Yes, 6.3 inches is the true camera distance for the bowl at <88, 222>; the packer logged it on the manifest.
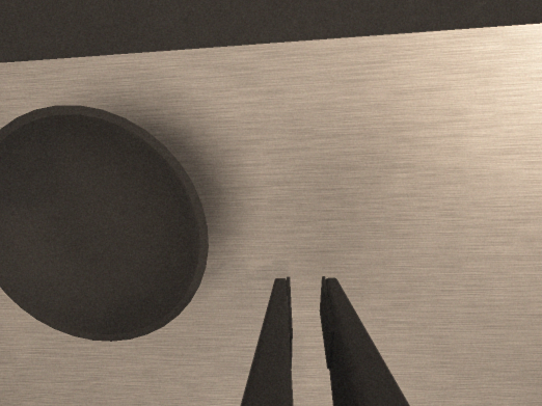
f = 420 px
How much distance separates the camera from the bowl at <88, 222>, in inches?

6.3 inches

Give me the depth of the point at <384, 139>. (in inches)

approximately 5.5 inches

